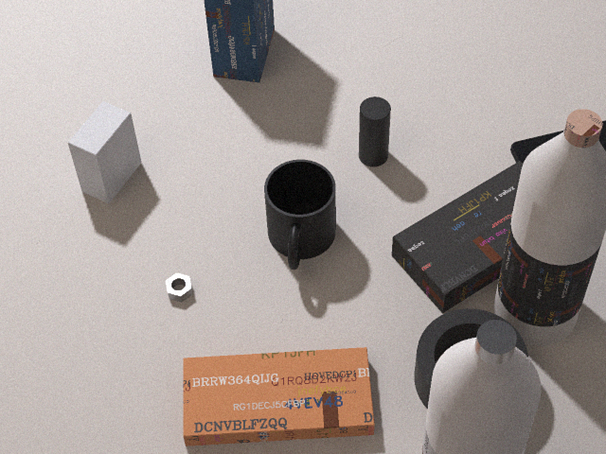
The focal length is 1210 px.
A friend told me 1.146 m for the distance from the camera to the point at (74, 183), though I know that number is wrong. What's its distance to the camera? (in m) approximately 1.399 m
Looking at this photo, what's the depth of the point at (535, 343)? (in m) approximately 1.261 m
